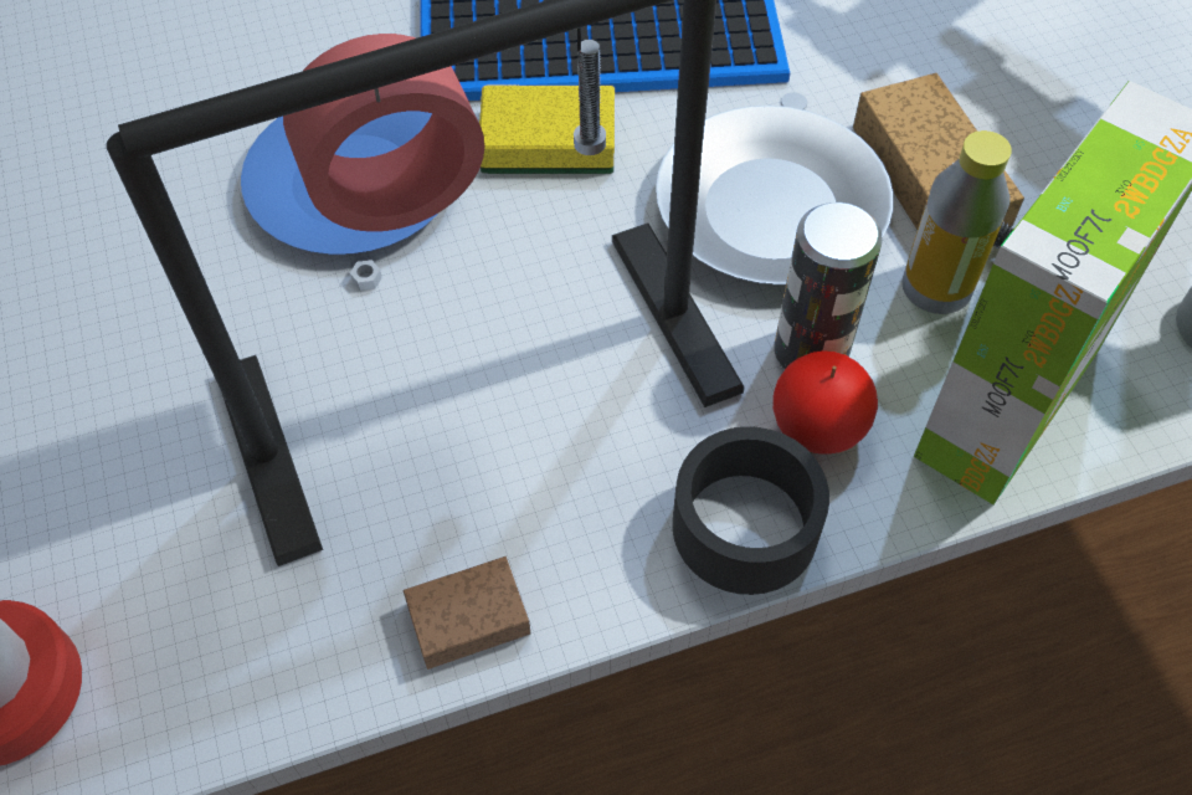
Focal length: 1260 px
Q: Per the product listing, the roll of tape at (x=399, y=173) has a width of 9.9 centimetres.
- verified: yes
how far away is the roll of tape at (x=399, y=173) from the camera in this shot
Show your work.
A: Real size ≈ 9.9 cm, as given
Edge pixels: (304, 183), (482, 130)
Size in pixels = sqrt((482 - 304)^2 + (183 - 130)^2) = 186 px
Distance from the camera = focal length * real size / size in pixels = 1260 * 9.9 / 186 = 67.1 cm
